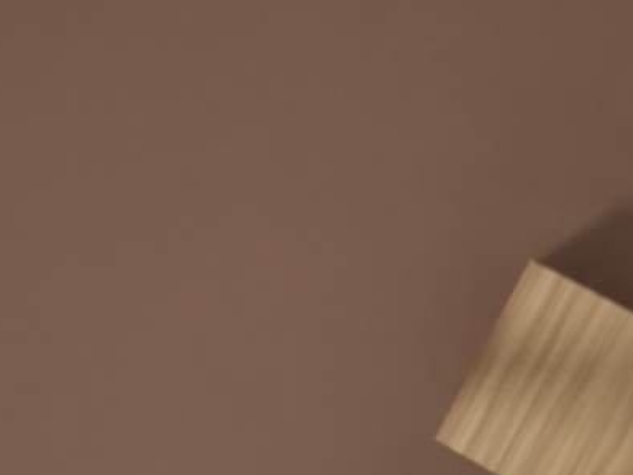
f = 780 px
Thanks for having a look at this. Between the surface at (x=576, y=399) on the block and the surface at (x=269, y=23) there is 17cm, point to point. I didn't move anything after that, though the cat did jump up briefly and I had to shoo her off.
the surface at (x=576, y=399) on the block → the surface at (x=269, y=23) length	17cm
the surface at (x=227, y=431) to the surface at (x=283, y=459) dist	2cm
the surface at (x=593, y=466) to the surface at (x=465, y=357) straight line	7cm
